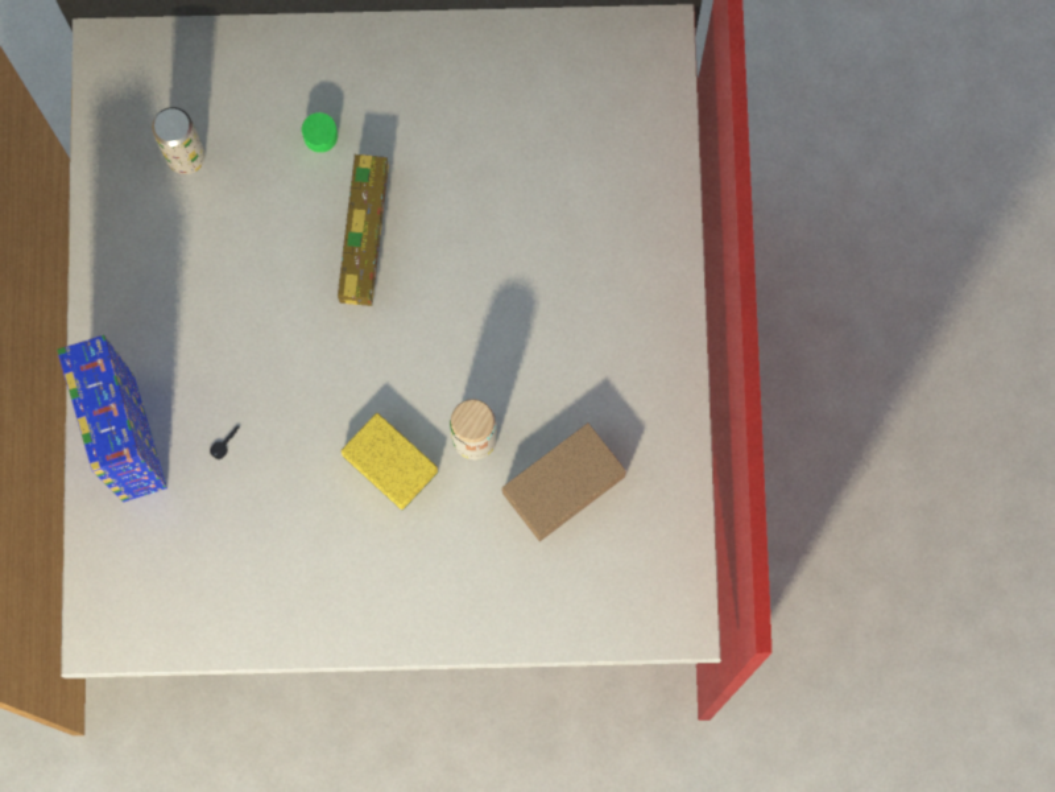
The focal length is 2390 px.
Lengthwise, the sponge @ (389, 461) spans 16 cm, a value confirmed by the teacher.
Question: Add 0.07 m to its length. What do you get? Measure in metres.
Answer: 0.23 m

